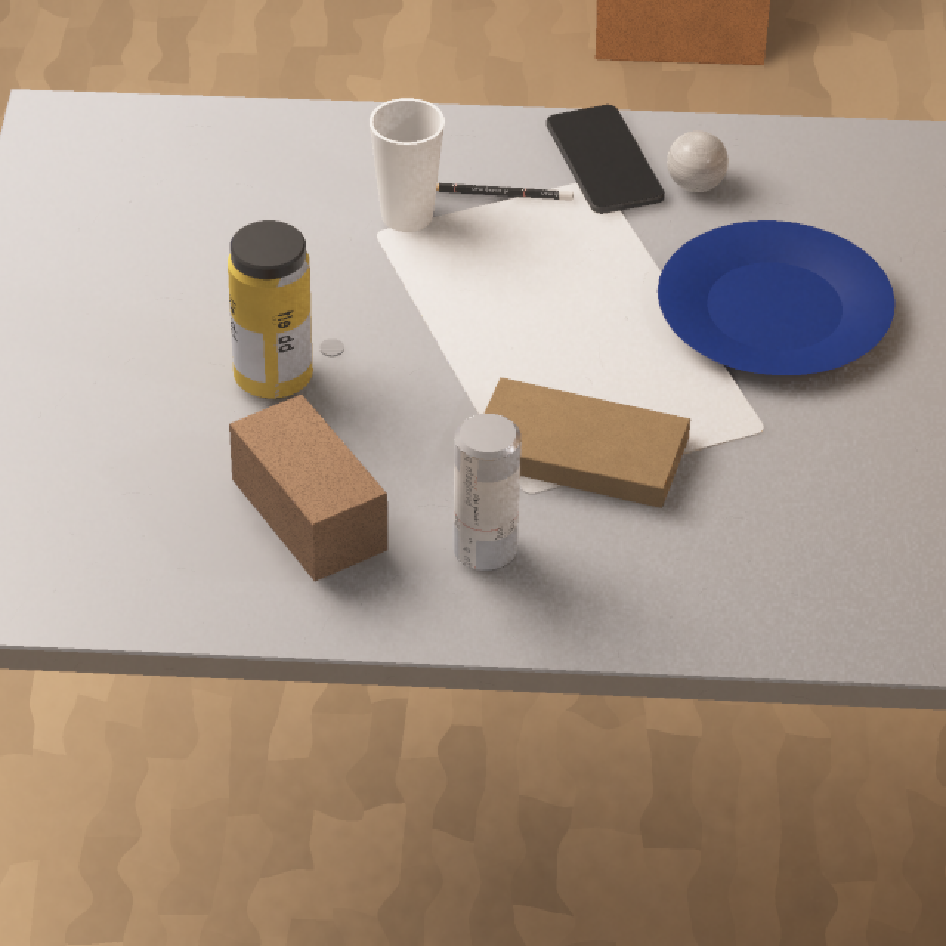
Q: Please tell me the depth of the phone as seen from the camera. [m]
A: 2.96
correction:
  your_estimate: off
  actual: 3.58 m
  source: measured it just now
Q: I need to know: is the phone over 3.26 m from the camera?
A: yes
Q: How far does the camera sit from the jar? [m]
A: 3.22
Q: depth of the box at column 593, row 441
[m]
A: 3.22
